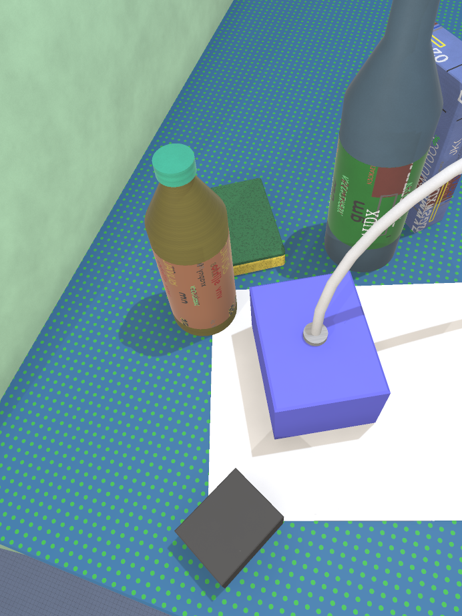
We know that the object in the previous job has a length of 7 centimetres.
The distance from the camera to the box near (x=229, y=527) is 40 centimetres.
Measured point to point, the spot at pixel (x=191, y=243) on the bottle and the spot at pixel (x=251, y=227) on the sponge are 17 centimetres apart.
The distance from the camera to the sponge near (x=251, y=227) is 56 centimetres.
